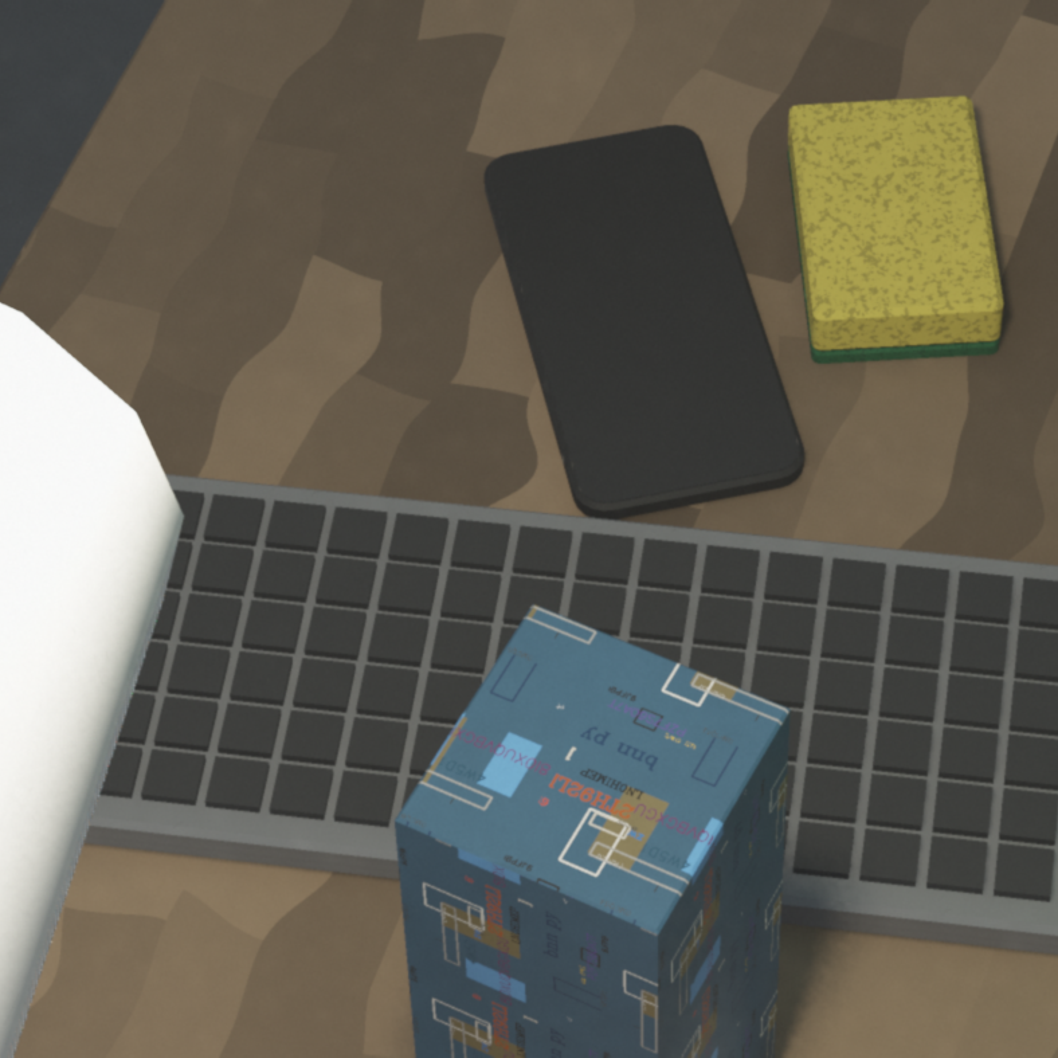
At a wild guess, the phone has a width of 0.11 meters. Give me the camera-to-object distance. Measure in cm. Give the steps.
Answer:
Actual size ≈ 7.4 cm
Edge pixels: (532, 353), (751, 289)
Size in pixels = √((751 - 532)² + (353 - 289)²) = 228 px
Focal length ≈ 4190 px
Distance = focal length · actual size / size in pixels = 4190 · 7.4 / 228 = 136.0 cm
